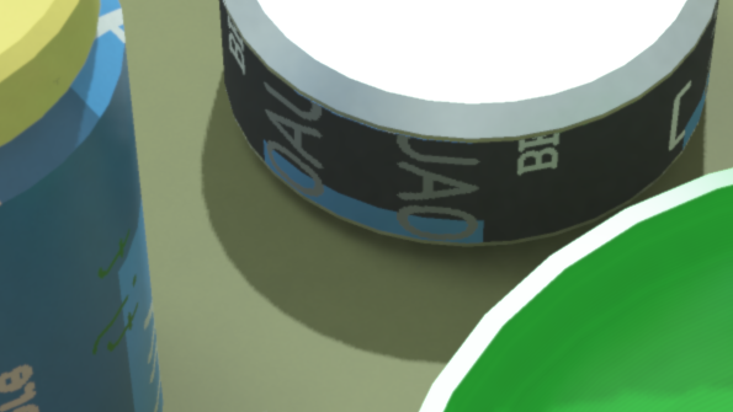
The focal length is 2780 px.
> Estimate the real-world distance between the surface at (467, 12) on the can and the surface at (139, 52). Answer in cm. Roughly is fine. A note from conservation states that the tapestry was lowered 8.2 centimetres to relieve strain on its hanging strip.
approximately 7 centimetres
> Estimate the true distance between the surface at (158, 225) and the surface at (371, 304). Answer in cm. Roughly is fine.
approximately 4 centimetres
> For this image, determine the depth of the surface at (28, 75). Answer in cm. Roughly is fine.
approximately 35 centimetres
